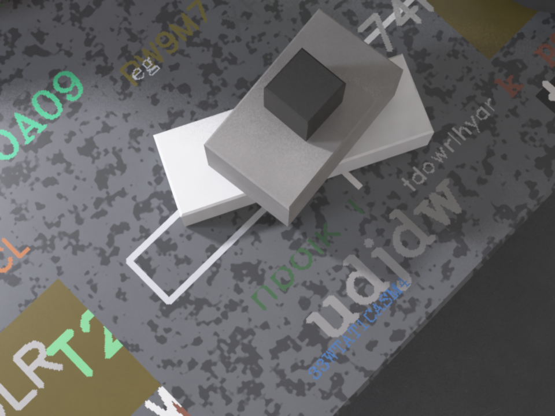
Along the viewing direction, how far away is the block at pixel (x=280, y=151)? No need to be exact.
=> Close to 16 inches.
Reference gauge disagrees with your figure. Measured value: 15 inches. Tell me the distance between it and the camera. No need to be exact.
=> The depth is 15 inches.
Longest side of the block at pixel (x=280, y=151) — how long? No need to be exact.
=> 3 inches.
